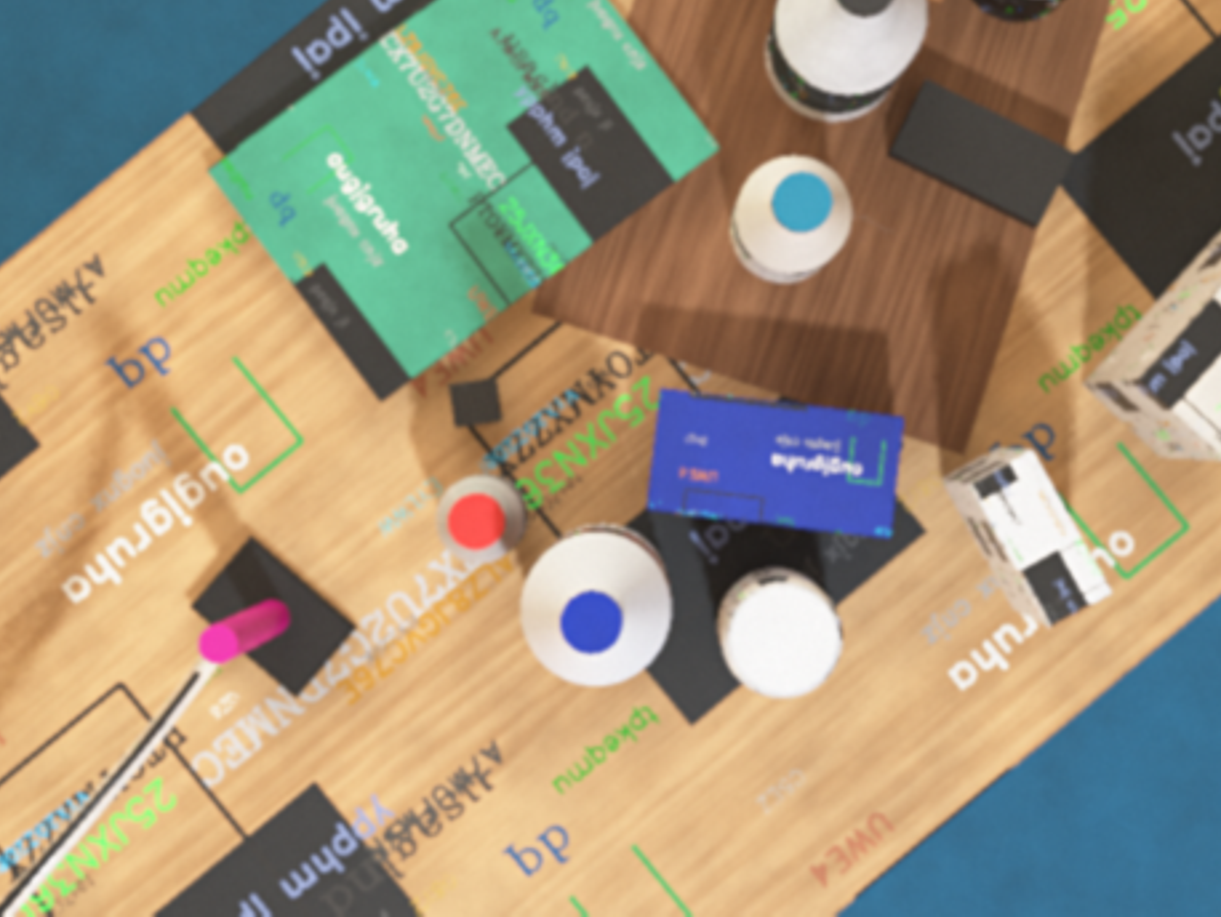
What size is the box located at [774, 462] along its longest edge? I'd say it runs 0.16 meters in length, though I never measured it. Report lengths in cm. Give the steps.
Distance: about 179.0 cm
Edge pixels: (653, 448), (897, 477)
Size in the image = sqrt((897 - 653)^2 + (477 - 448)^2) = 246 px
Focal length: about 3310 px
True size = distance * size in the image / focal length = 179.0 * 246 / 3310 = 13.3 cm
